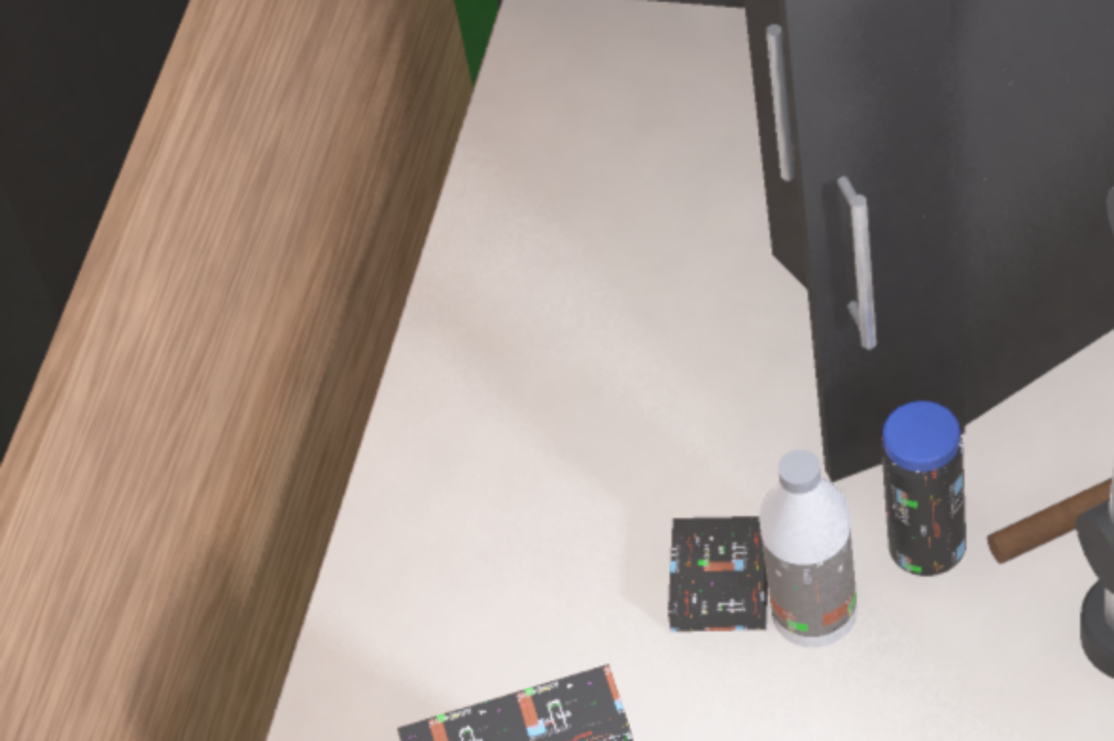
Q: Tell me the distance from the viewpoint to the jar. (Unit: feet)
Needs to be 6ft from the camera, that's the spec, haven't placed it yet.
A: 7ft
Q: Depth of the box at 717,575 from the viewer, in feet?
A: 8ft
